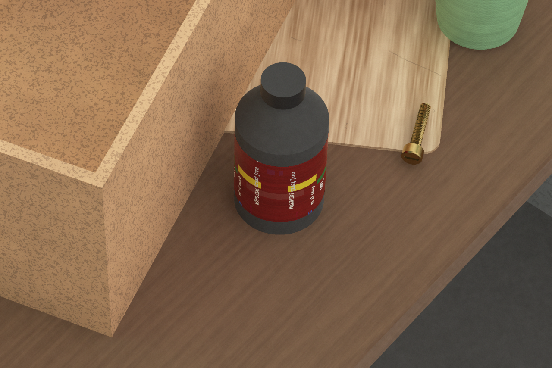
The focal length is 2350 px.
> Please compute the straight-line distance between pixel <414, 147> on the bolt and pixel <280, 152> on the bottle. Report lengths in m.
0.14 m
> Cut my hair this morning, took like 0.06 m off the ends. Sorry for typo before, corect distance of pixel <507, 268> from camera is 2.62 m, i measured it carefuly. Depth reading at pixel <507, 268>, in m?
2.62 m
